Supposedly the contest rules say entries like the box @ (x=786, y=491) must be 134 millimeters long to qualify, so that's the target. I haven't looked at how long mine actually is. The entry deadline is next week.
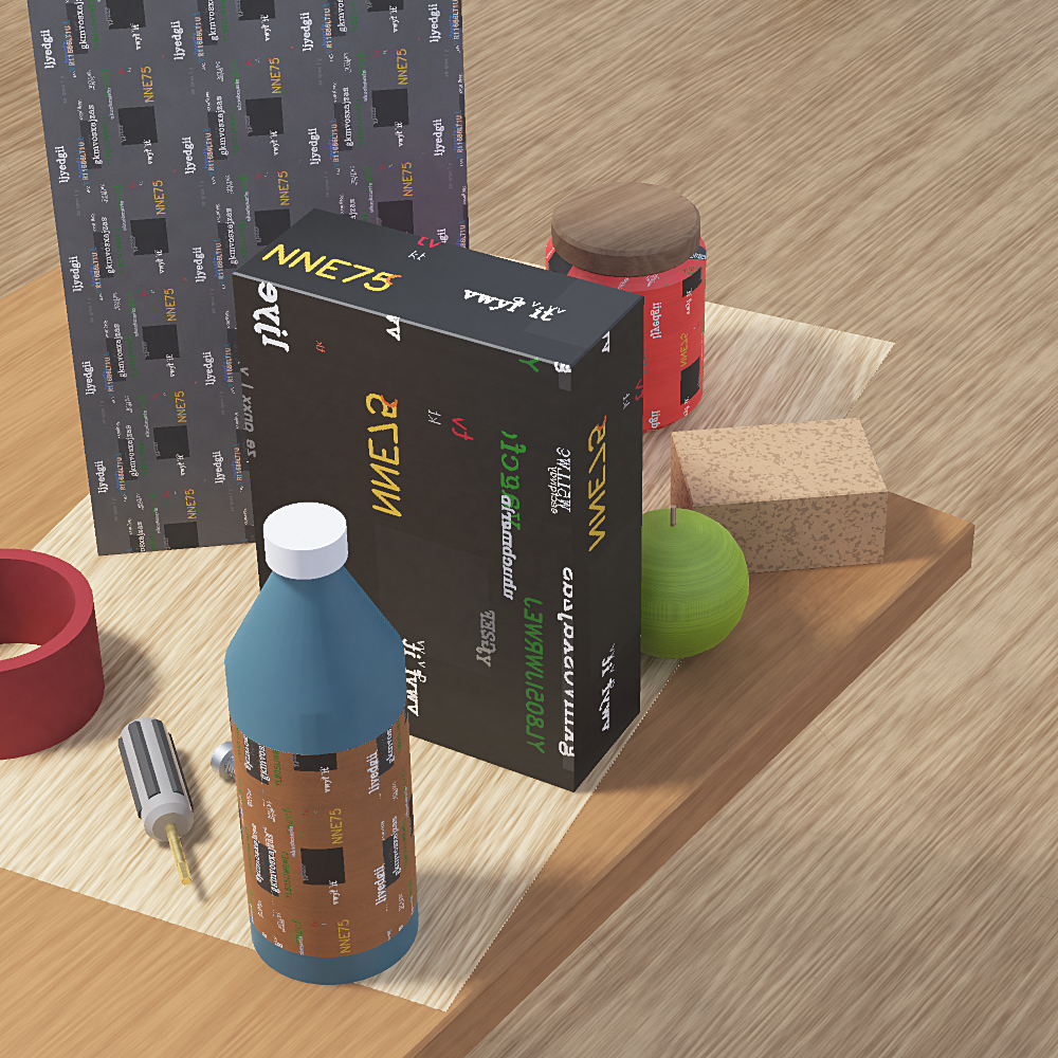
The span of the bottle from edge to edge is 66 millimeters.
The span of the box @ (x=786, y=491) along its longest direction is 102 millimeters.
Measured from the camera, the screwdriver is 1178 millimeters away.
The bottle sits 1045 millimeters from the camera.
